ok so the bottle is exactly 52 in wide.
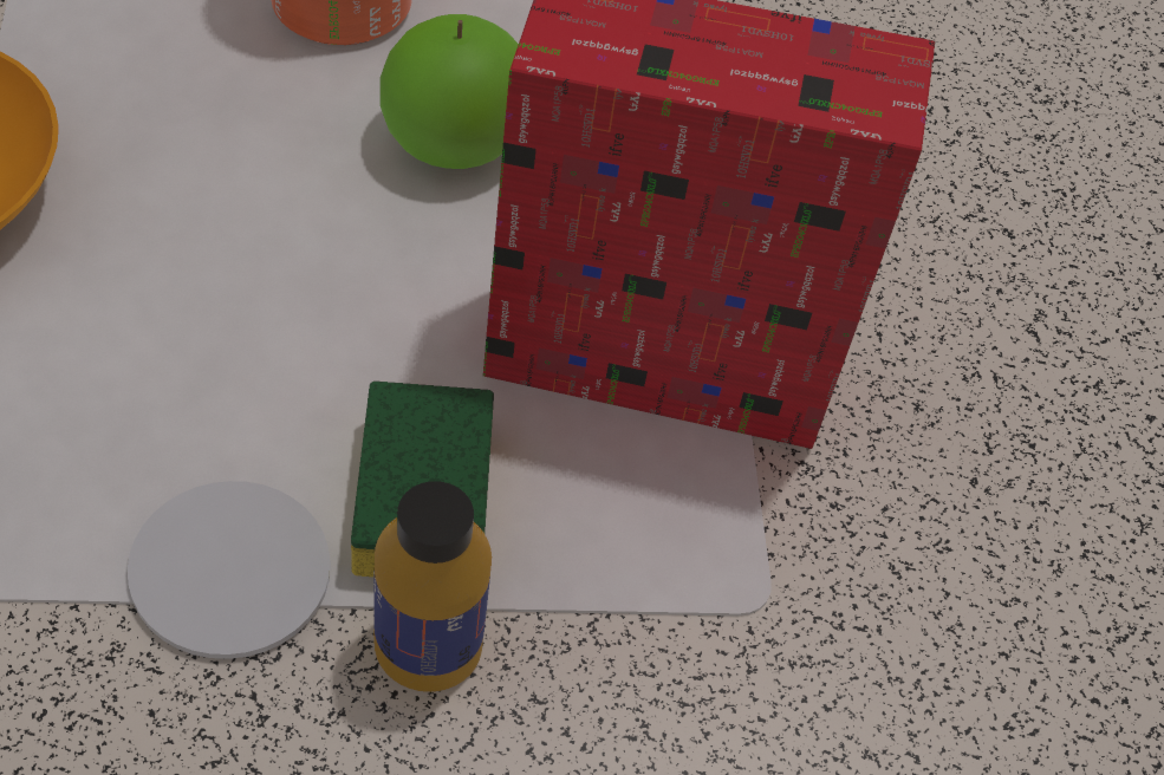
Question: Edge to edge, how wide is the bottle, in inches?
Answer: 52 in can't be right. It looks like about 1.8 in.

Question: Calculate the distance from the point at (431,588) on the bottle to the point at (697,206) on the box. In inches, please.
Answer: 7.6 in

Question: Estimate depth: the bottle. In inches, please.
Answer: 26.3 in

